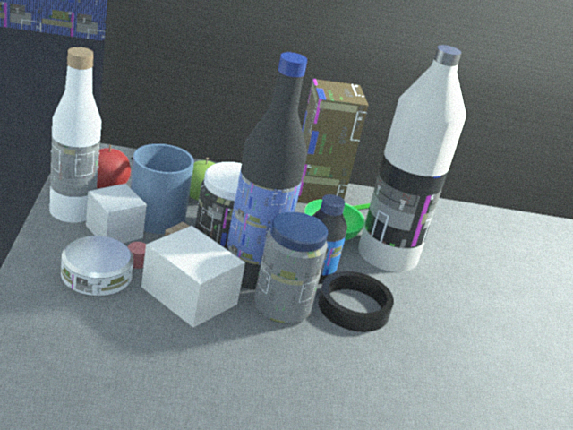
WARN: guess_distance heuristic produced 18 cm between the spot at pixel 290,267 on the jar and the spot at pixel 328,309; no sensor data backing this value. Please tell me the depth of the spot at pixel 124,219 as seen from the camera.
104.7 cm
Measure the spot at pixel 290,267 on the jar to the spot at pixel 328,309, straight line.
10.1 cm
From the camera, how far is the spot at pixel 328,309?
100.5 cm
